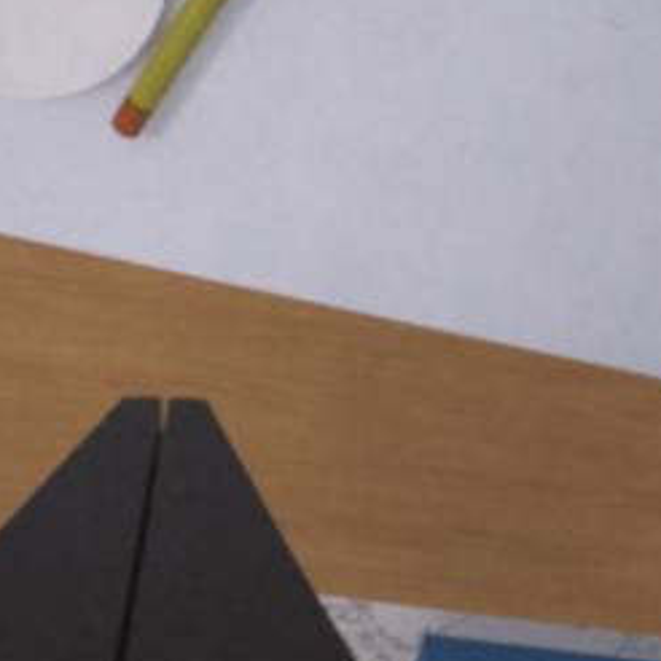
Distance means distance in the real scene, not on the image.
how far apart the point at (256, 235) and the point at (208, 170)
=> Going straight from the point at (256, 235) to the point at (208, 170) covers 3cm.
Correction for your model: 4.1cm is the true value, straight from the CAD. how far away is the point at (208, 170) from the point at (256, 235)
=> The point at (256, 235) and the point at (208, 170) are 4.1cm apart.
